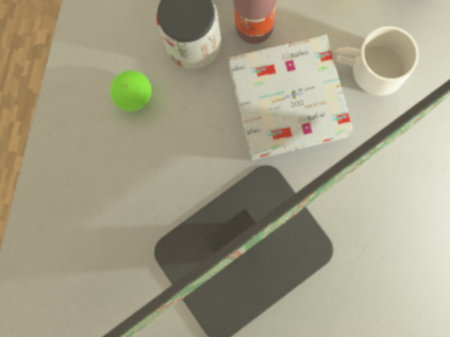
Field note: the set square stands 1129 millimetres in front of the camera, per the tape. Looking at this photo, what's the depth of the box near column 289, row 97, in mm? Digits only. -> 1056
